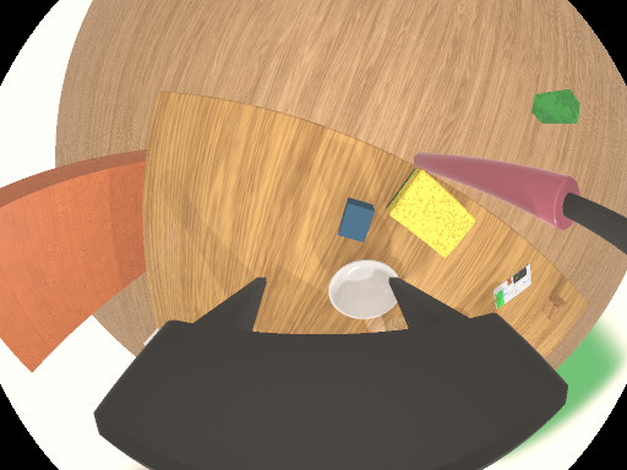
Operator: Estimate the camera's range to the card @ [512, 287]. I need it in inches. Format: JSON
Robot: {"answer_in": 9.8}
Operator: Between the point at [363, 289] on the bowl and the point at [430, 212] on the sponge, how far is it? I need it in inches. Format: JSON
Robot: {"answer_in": 5.5}
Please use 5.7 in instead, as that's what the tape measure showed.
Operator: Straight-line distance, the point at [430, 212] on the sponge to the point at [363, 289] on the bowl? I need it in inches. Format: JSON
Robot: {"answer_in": 5.7}
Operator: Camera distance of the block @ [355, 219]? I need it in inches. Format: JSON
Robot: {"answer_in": 9.2}
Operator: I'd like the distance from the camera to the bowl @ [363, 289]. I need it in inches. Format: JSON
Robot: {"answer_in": 11.7}
